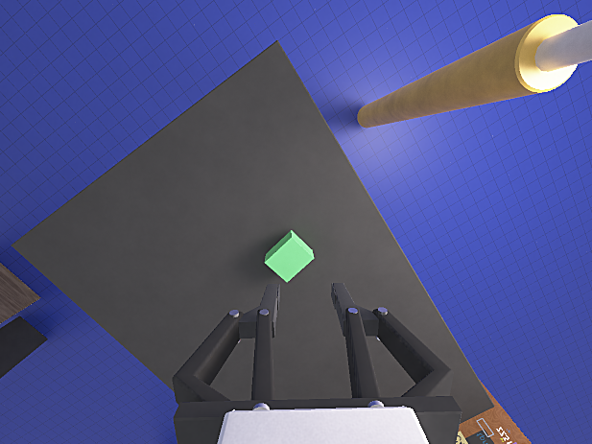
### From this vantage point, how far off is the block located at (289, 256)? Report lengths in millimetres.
The block located at (289, 256) sits about 389 millimetres away.

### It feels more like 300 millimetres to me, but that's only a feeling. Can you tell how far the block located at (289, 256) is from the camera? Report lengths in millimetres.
The block located at (289, 256) sits about 389 millimetres away.

